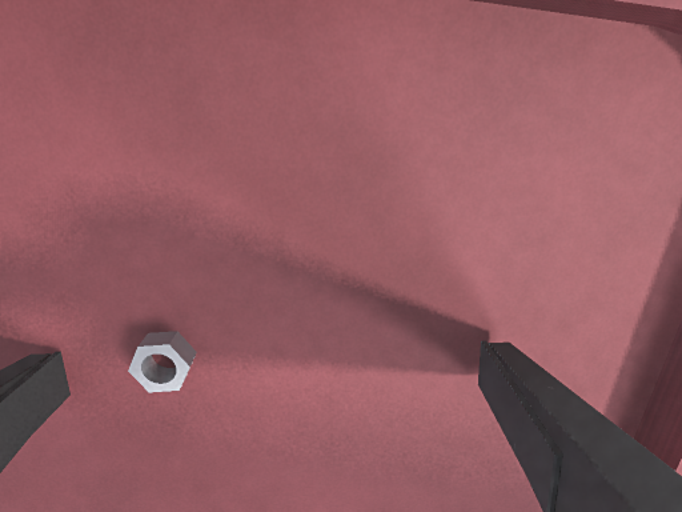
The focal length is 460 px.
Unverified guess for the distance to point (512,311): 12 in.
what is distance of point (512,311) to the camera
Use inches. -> 5 in
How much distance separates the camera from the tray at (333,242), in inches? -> 4 in
